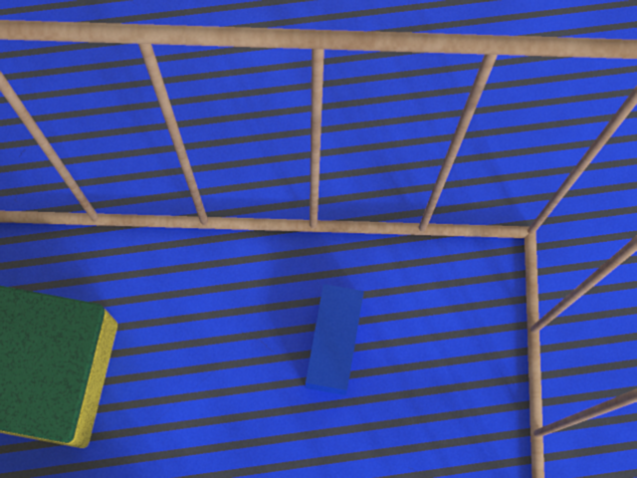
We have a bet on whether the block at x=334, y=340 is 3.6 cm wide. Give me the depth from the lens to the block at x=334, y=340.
about 42.7 cm

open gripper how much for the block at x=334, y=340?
about 1.8 cm

